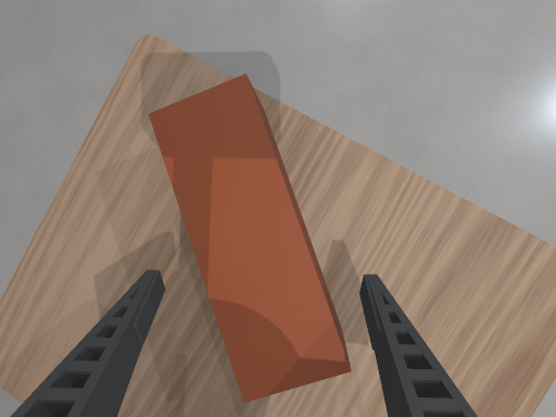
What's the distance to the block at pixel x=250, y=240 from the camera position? 14.4 cm
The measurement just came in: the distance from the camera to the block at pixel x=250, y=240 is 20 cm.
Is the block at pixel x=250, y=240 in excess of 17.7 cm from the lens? Yes
